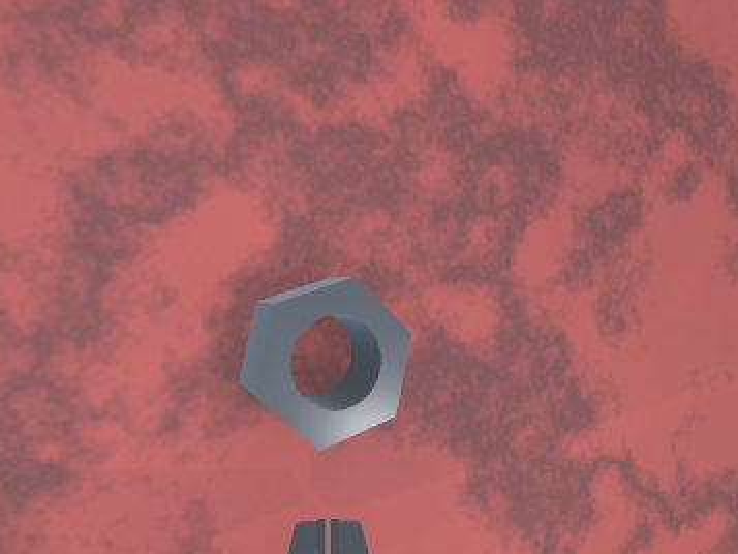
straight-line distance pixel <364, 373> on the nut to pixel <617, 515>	10.3 cm
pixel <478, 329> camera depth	14.6 cm
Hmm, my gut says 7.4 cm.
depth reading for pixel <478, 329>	14.6 cm
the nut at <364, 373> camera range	12.2 cm
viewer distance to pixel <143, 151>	11.3 cm
